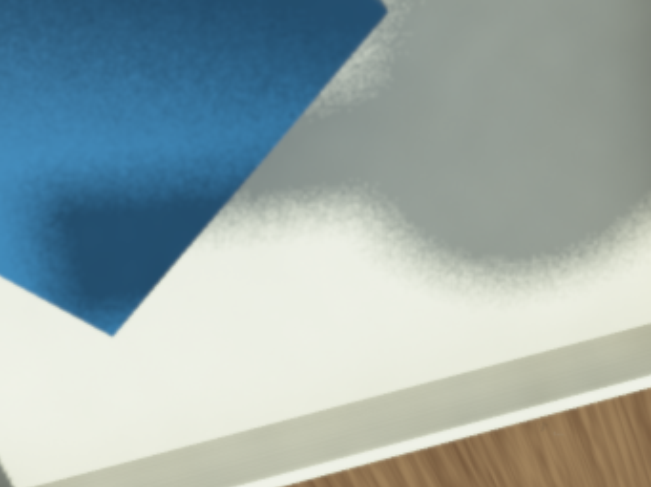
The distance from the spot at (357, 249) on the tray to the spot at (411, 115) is 3 cm.
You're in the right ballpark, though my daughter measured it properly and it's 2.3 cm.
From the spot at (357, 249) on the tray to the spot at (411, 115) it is 2.3 cm.
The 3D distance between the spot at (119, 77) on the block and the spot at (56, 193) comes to 1.6 cm.
